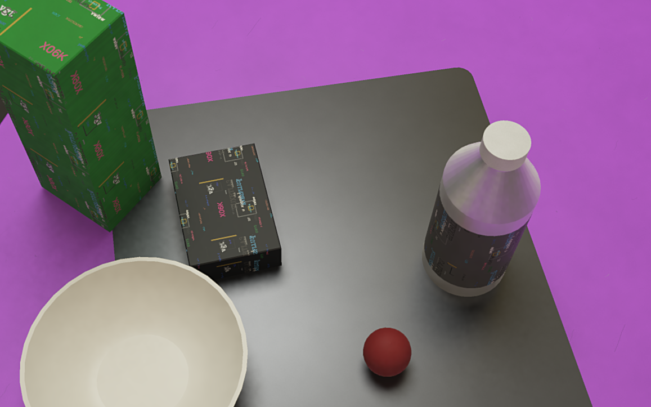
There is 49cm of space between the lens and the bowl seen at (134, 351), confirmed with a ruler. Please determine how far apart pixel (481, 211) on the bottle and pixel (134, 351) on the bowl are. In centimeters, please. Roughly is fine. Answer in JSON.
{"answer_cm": 21}

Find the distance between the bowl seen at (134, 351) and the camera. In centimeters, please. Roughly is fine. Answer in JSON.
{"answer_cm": 49}

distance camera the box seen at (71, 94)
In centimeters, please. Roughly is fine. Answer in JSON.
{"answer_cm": 42}

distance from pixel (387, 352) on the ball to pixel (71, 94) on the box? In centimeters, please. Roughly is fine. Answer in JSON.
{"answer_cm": 21}

